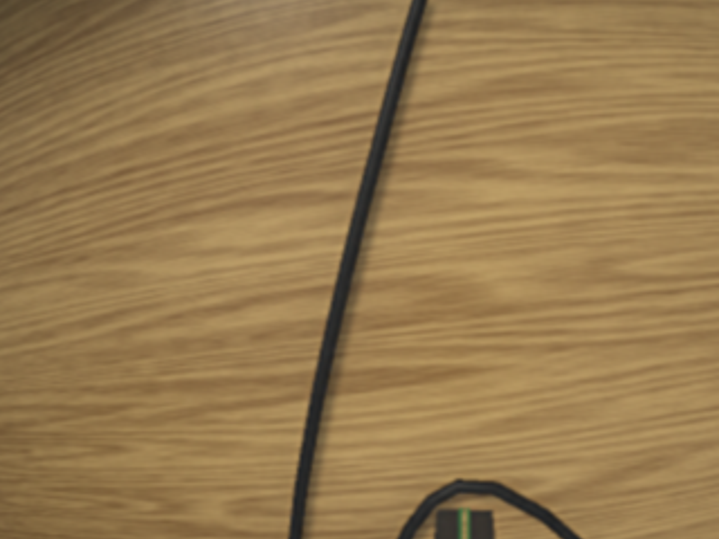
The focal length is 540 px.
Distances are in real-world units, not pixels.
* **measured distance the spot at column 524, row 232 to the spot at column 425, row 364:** 5 centimetres.
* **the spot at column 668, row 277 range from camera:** 14.5 centimetres.
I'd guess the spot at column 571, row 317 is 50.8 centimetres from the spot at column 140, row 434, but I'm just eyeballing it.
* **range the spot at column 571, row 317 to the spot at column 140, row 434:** 15.5 centimetres.
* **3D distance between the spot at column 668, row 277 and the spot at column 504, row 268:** 5.2 centimetres.
